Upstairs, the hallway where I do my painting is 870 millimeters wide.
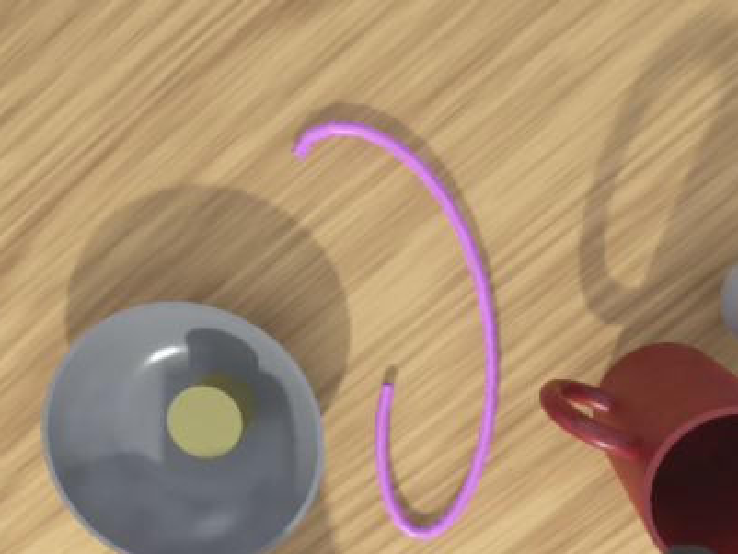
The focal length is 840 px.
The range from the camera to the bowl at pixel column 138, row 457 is 424 millimeters.
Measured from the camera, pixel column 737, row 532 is 326 millimeters away.
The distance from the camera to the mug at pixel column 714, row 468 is 383 millimeters.
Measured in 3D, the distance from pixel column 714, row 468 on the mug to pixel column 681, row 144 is 153 millimeters.
